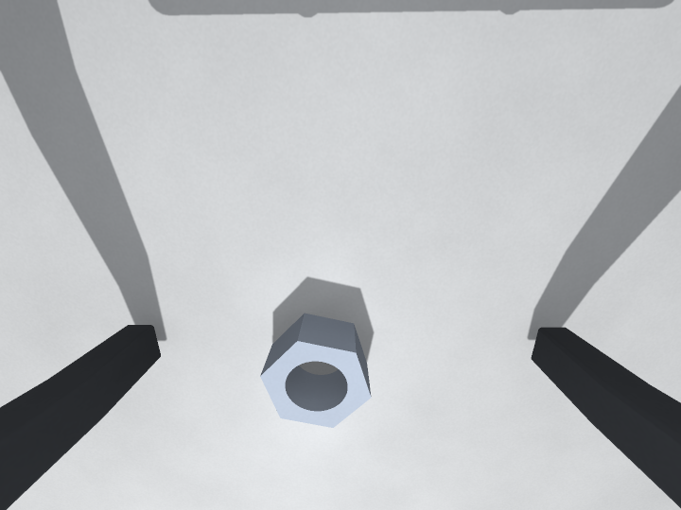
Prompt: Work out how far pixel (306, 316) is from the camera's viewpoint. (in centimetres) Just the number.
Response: 8

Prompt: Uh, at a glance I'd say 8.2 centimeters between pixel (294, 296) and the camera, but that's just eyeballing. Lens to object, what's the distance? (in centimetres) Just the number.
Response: 8.1

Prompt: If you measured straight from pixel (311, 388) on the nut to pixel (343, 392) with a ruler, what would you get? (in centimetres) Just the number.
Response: 1.2

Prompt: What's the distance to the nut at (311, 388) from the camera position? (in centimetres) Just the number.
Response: 8.4

